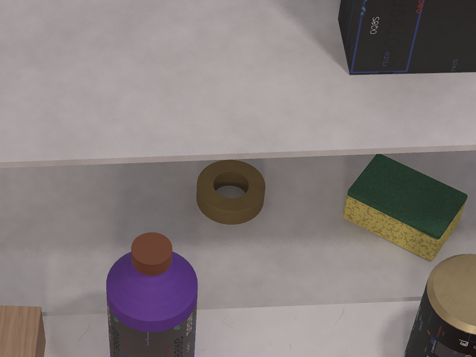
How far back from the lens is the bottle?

Roughly 31.8 inches.

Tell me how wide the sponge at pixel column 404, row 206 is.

Roughly 2.6 inches.

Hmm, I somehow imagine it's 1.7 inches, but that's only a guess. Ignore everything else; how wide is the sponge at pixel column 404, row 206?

Roughly 2.6 inches.

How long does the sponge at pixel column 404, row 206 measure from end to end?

Roughly 3.7 inches.

